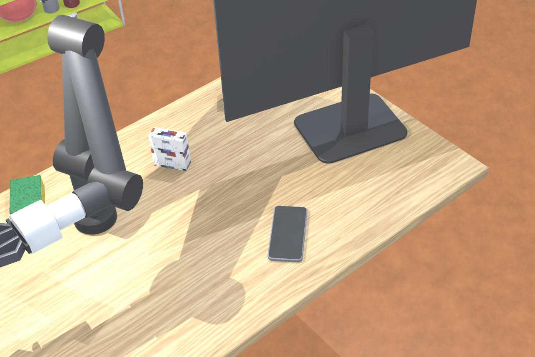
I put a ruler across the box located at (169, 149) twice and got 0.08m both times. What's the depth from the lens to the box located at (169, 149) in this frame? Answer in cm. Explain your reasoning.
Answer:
Actual span = 8.0 cm (from the question)
Edge pixels: (150, 145), (189, 152)
Span in pixels = sqrt((189 - 150)^2 + (152 - 145)^2) = 40 px
Focal length ≈ 820 px
Distance = focal length * actual span / span in pixels = 820 * 8.0 / 40 = 164.0 cm
